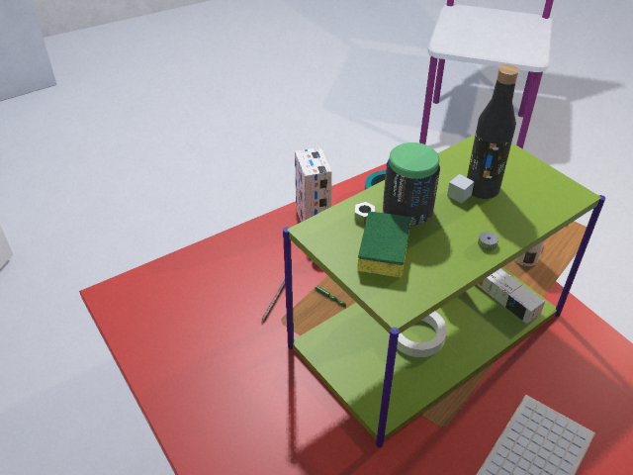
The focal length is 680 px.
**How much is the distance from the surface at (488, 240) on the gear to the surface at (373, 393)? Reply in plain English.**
~36 cm

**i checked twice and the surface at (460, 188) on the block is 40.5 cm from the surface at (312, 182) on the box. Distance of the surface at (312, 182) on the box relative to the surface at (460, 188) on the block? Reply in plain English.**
No need to estimate: it's 40.5 cm.

